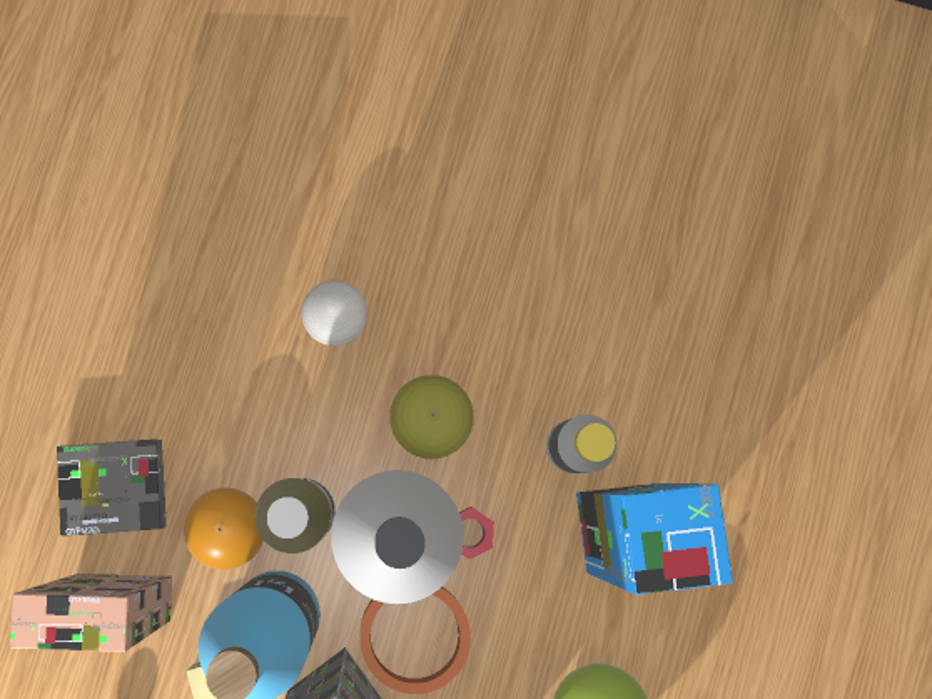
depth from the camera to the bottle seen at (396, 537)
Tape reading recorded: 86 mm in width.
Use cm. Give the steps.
Real size ≈ 8.6 cm (your figure)
Edge pixels: (331, 536), (463, 536)
Size in pixels = 463 - 331 = 132 px
Focal length ≈ 1110 px
Depth = focal length · real size / size in pixels = 1110 · 8.6 / 132 = 72.3 cm
